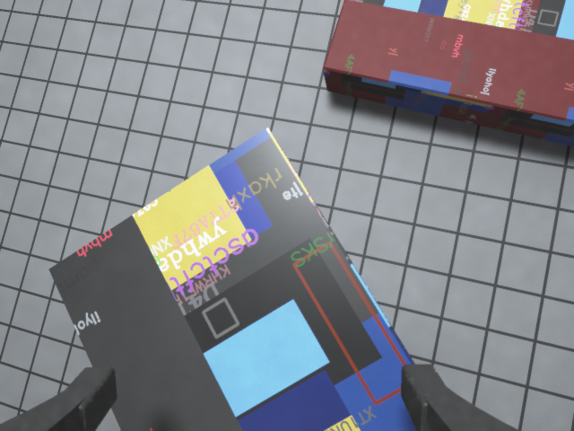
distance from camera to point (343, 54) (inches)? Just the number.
7.4
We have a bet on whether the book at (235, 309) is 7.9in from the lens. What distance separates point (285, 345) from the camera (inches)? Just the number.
7
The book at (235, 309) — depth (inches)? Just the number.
7.2
